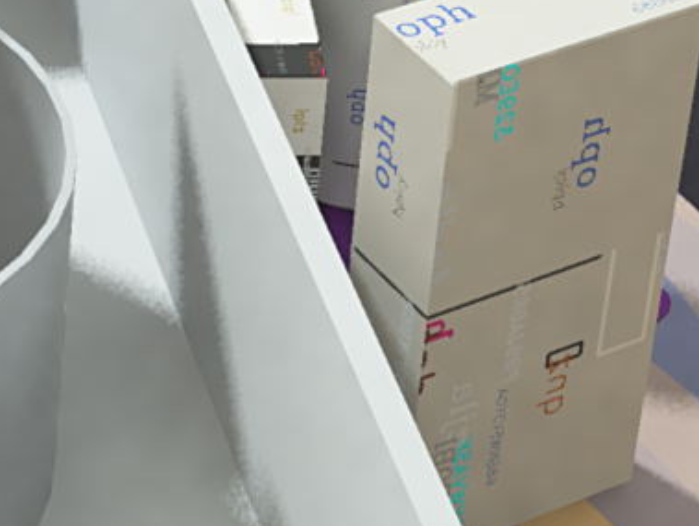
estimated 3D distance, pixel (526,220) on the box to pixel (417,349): 0.048 m
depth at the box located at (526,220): 1.028 m
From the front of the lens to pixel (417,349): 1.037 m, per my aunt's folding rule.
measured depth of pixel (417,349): 1.037 m
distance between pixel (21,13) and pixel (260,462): 0.28 m
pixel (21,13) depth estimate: 1.306 m
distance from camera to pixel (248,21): 1.149 m
